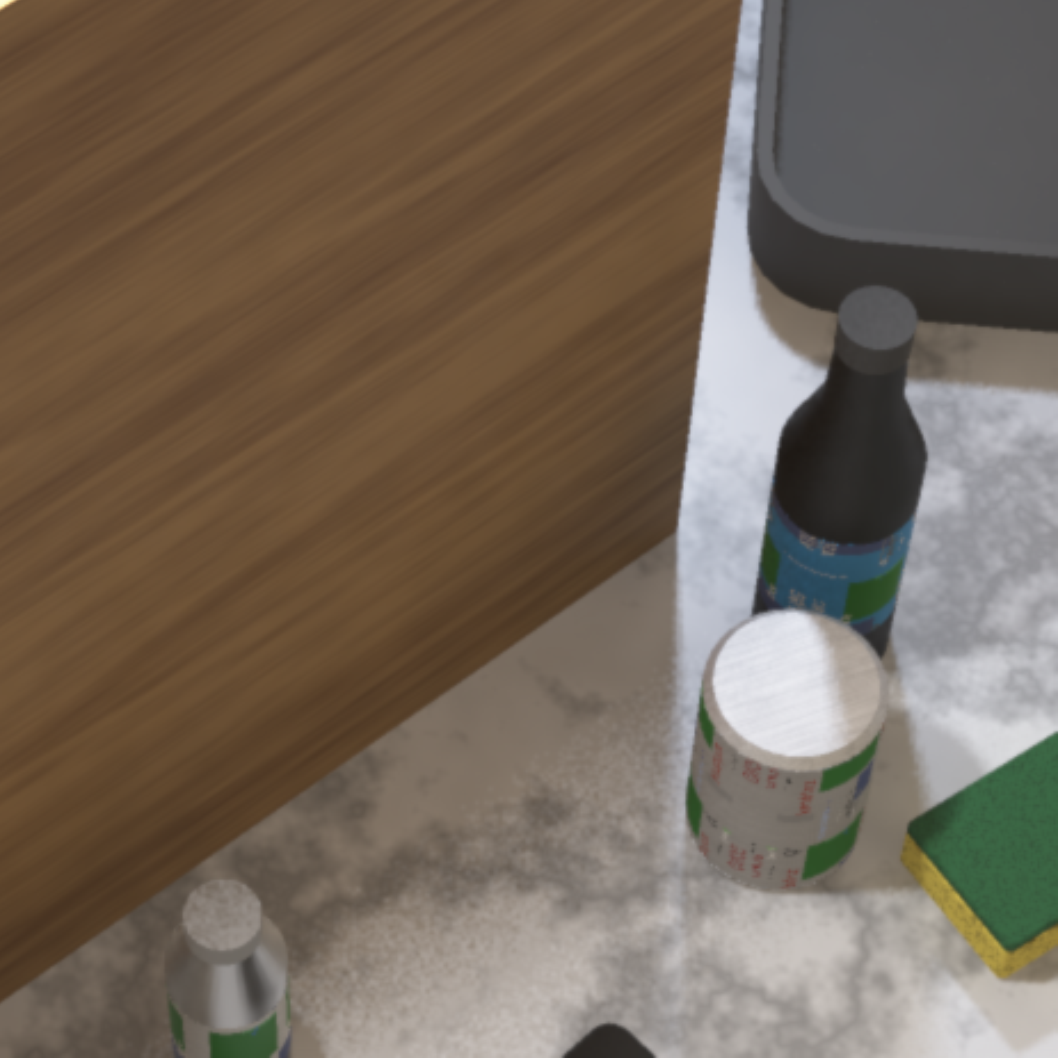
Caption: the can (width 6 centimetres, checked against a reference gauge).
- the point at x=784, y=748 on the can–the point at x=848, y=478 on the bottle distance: 9 centimetres.
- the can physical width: 6 centimetres.
